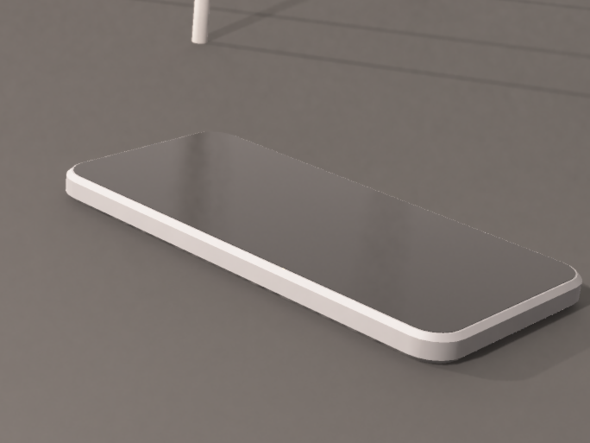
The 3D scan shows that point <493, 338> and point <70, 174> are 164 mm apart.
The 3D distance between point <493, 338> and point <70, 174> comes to 164 mm.
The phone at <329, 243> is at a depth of 479 mm.
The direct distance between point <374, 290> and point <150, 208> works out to 88 mm.
